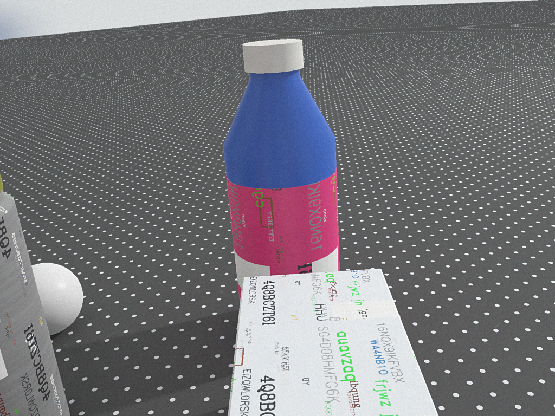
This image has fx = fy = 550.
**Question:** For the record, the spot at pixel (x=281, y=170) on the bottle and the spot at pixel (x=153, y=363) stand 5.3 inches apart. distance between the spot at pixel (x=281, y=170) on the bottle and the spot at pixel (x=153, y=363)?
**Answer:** 5.3 inches

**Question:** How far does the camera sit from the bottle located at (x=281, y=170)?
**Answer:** 10.5 inches

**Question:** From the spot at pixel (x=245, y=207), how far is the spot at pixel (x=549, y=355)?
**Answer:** 7.1 inches

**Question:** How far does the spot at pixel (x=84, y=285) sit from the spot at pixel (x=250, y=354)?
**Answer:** 9.5 inches

